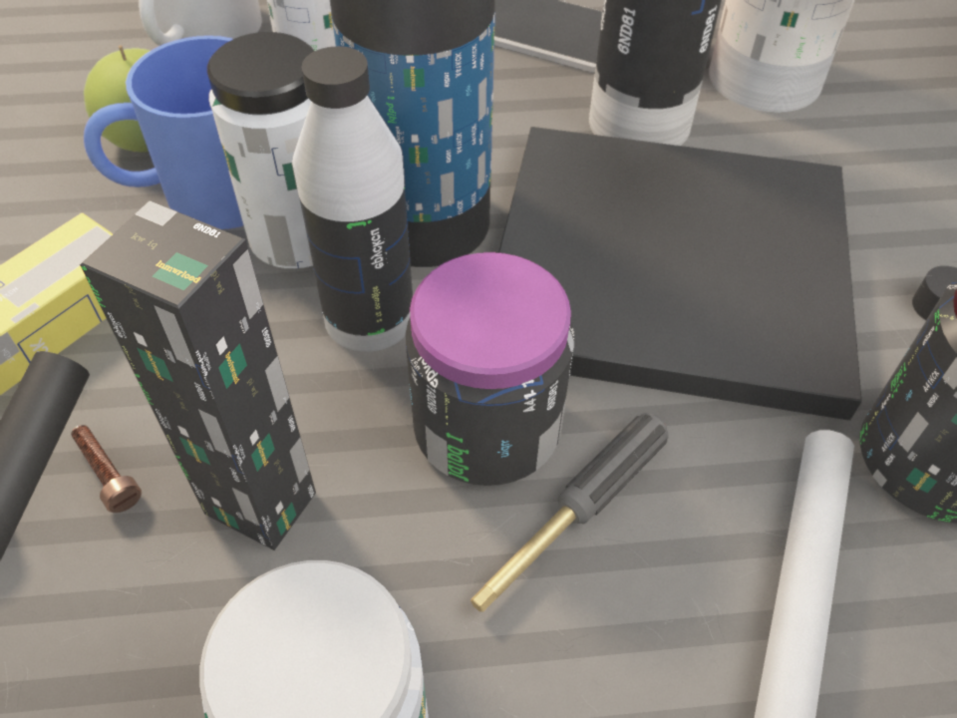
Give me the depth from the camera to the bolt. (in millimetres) 451 millimeters
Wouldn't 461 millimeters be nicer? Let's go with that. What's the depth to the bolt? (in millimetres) 451 millimeters
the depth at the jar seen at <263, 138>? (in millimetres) 481 millimeters
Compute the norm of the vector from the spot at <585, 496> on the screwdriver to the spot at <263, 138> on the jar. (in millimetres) 258 millimeters
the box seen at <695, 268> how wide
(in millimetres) 215 millimeters
